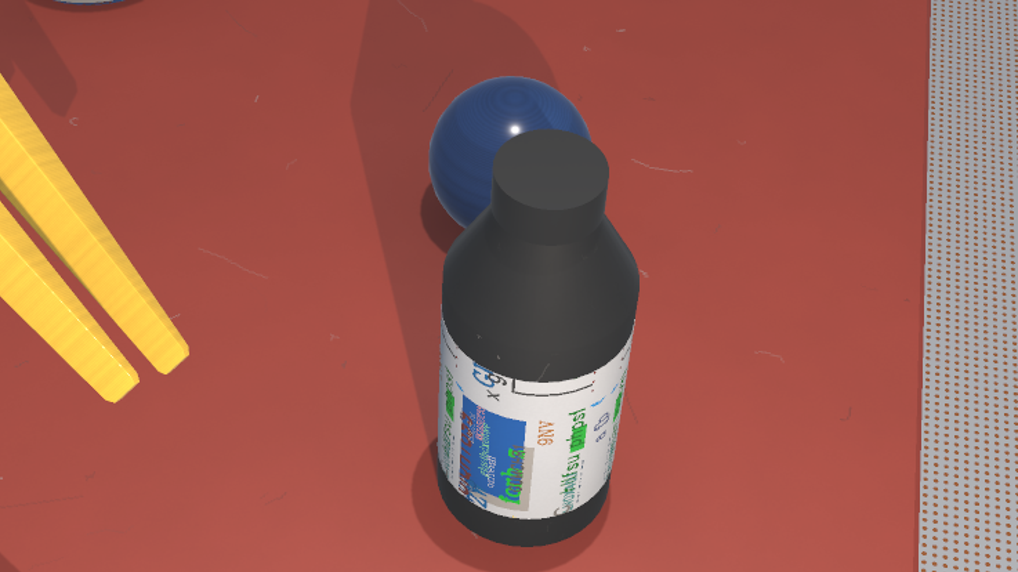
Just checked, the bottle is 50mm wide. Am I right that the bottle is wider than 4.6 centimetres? Yes.
